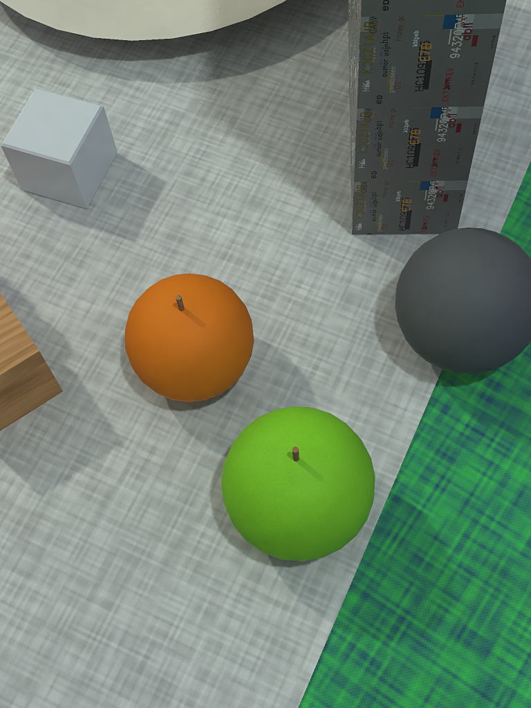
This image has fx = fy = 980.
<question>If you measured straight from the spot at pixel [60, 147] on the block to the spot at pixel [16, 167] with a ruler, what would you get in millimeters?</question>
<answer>33 mm.</answer>
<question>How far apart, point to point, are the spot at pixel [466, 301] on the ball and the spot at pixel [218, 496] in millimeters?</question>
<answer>142 mm.</answer>
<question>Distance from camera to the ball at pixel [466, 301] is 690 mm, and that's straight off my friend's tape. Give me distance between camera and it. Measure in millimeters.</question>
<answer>690 mm.</answer>
